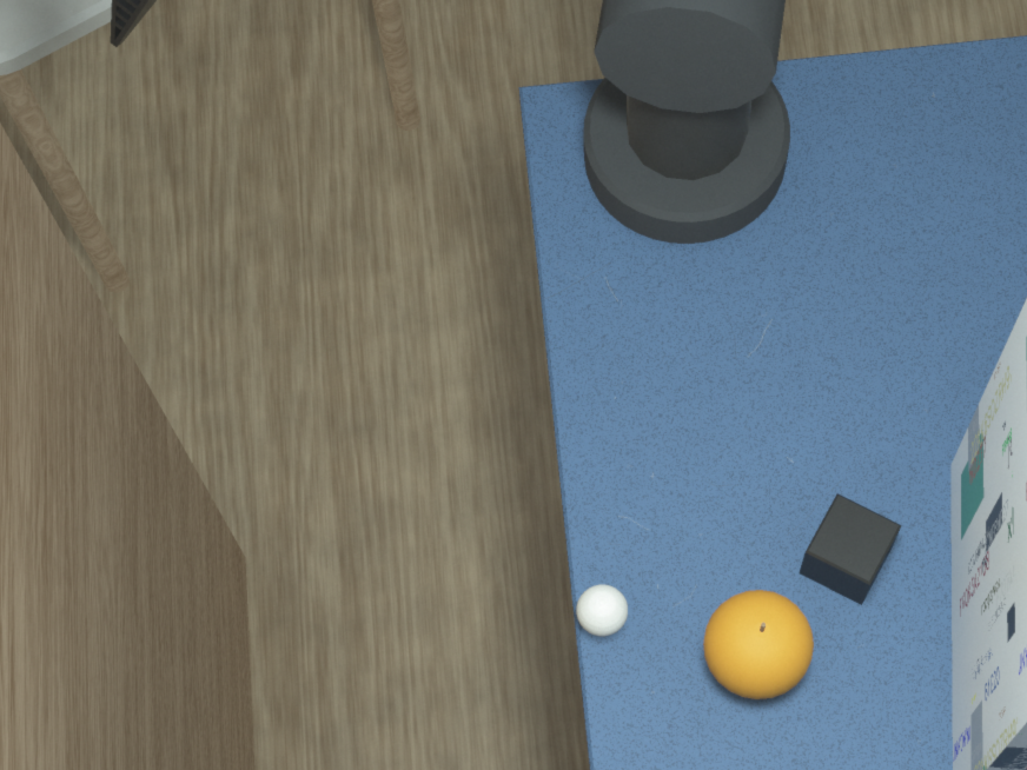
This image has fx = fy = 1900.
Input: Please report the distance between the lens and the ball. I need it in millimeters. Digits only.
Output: 1053
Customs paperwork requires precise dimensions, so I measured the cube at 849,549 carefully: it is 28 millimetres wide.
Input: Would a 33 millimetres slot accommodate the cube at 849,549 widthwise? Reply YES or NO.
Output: YES
